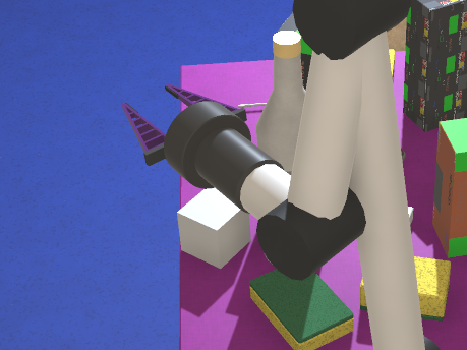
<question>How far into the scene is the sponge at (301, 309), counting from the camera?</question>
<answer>1.174 meters</answer>
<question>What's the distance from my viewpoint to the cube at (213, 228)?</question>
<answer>1.235 meters</answer>
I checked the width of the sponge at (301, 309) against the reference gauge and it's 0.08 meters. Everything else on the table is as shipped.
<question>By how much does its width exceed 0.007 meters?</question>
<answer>0.073 meters</answer>
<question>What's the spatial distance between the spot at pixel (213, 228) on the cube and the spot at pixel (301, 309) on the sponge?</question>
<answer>0.157 meters</answer>
